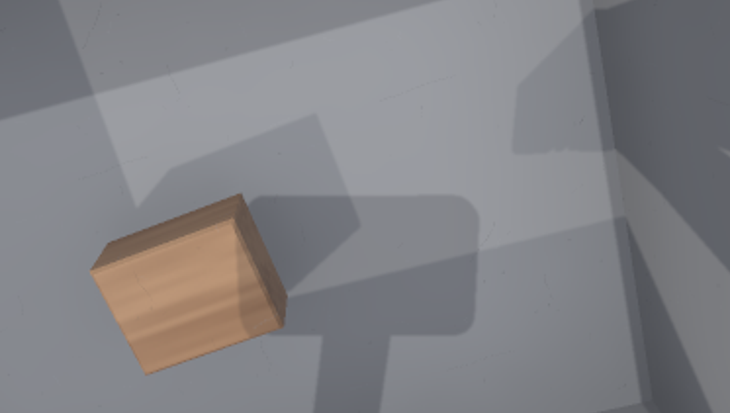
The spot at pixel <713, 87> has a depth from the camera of 12 cm.
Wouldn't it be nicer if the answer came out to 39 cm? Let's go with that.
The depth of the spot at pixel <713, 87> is 12 cm.
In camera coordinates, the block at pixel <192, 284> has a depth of 17 cm.
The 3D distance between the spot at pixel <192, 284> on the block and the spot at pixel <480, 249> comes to 6 cm.
